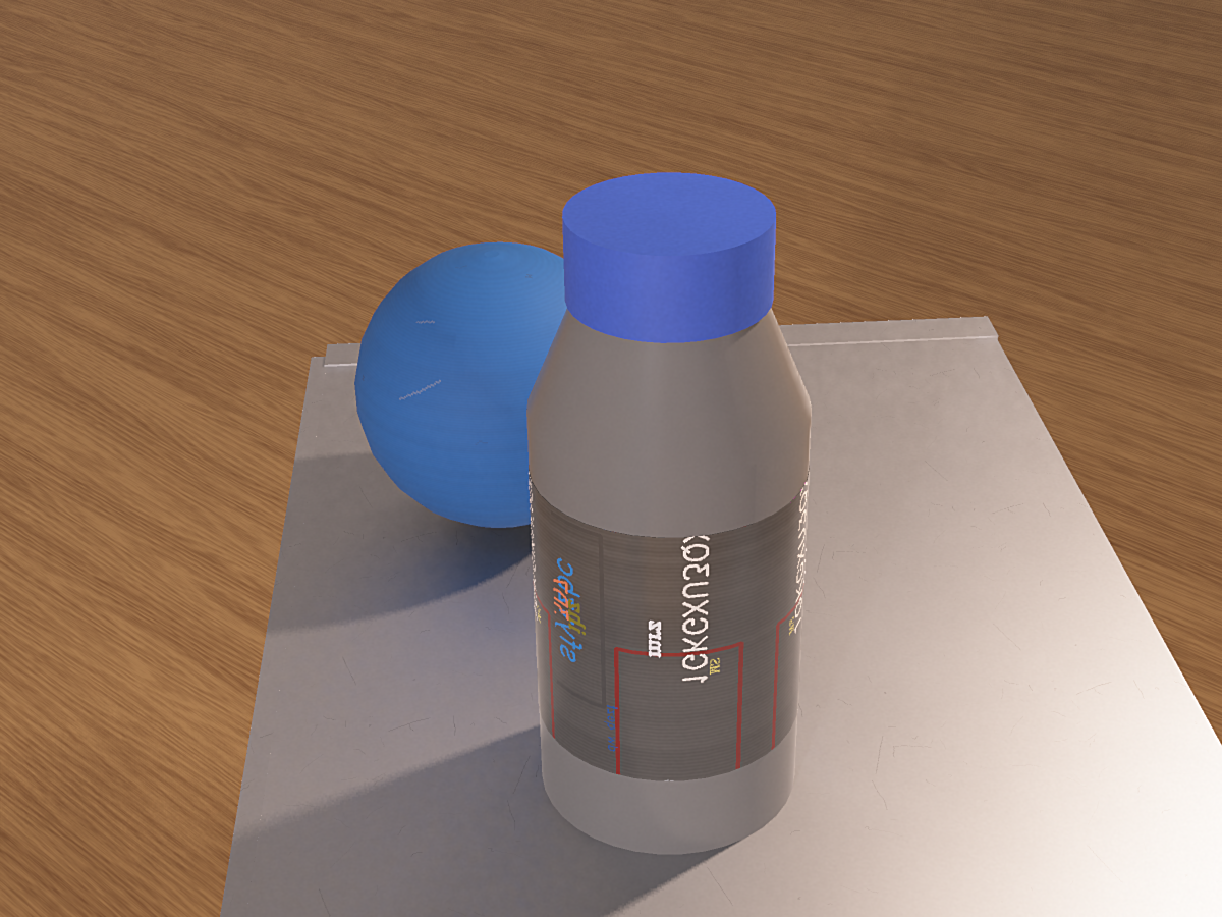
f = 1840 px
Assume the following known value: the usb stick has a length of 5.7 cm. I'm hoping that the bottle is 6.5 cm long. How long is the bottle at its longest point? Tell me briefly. 10.6 cm or so.
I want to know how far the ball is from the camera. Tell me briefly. 33.9 cm or so.
